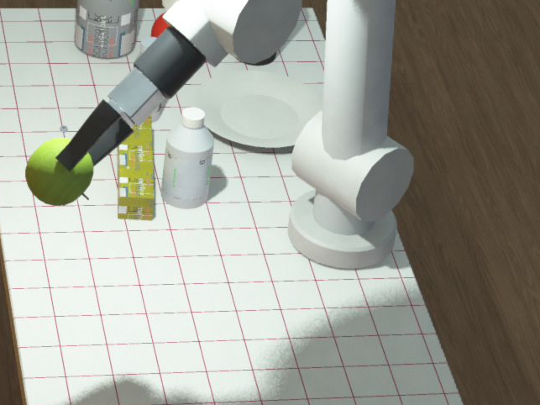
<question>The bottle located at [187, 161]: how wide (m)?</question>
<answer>0.06</answer>
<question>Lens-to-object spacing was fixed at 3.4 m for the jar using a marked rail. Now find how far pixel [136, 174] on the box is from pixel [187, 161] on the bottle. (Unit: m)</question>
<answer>0.08</answer>
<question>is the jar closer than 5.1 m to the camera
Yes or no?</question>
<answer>yes</answer>
